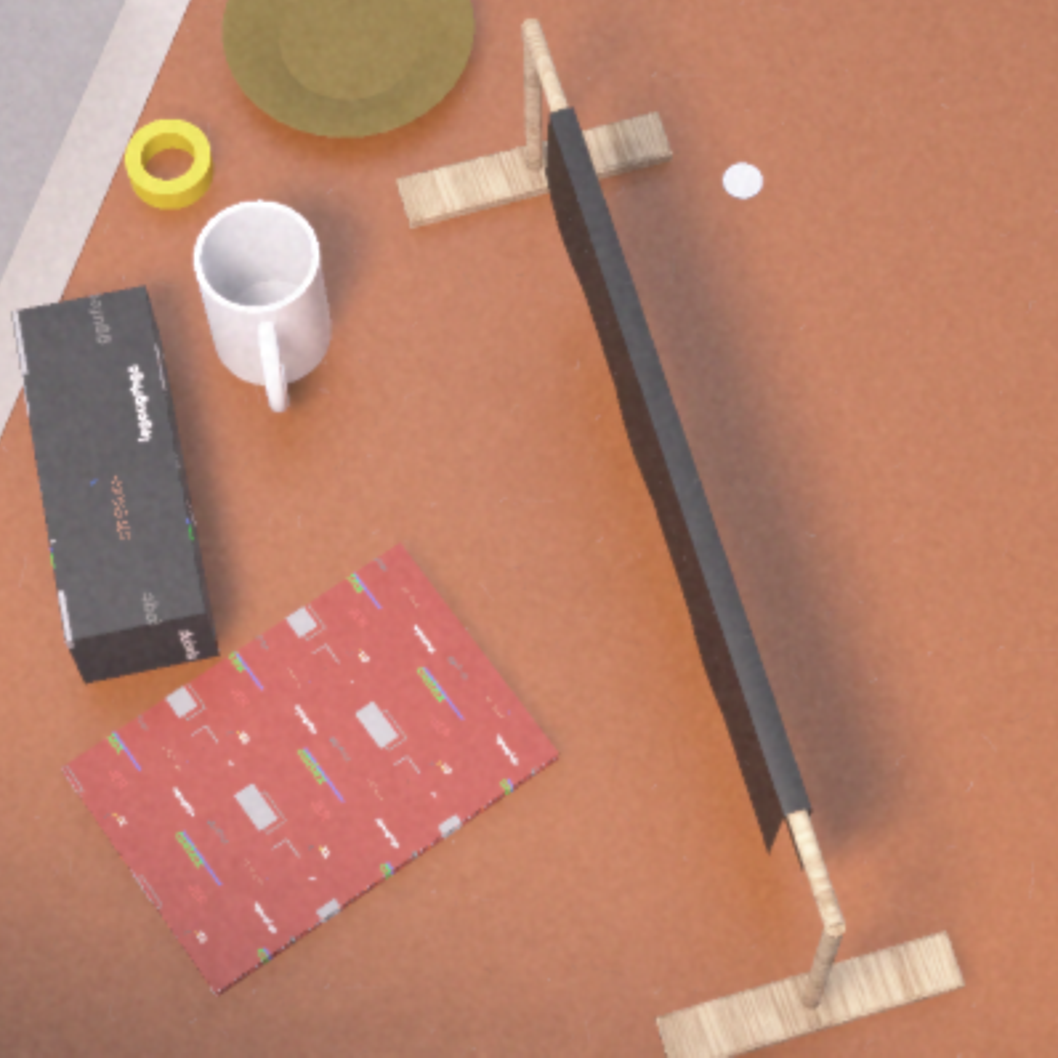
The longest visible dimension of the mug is 0.3 feet.
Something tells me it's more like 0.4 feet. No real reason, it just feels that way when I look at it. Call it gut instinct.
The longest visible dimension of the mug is 0.3 feet.
